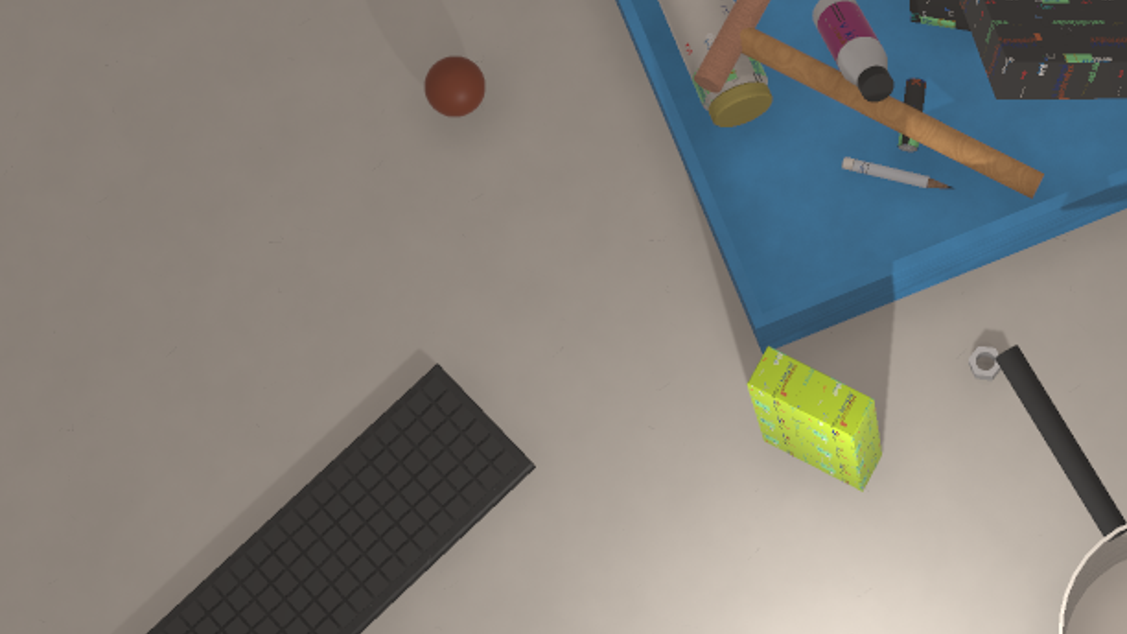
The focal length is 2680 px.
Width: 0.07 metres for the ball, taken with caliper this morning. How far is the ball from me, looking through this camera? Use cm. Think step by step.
Real span = 7.0 cm (given)
Edge pixels: (433, 107), (476, 64)
Apparent span = √((476 - 433)² + (107 - 64)²) = 61 px
Distance from the camera = focal length × real span / apparent span = 2680 × 7.0 / 61 = 307.5 cm
